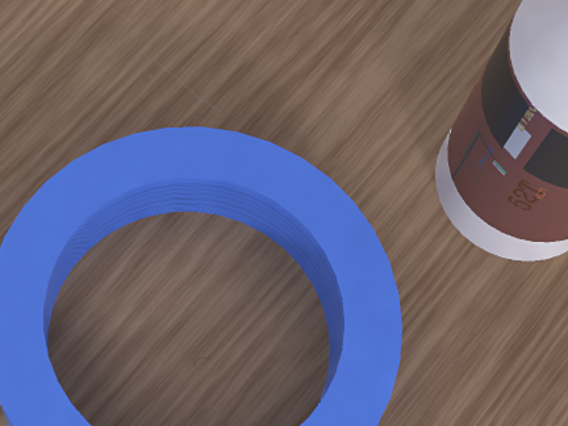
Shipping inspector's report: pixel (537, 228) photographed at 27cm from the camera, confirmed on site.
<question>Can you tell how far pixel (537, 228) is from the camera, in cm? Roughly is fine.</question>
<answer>27cm</answer>
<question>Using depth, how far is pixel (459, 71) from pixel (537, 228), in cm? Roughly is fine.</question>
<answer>5cm</answer>
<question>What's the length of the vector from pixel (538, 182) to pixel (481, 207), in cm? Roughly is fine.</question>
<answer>2cm</answer>
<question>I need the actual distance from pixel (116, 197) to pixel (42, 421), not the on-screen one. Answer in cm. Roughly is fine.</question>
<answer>5cm</answer>
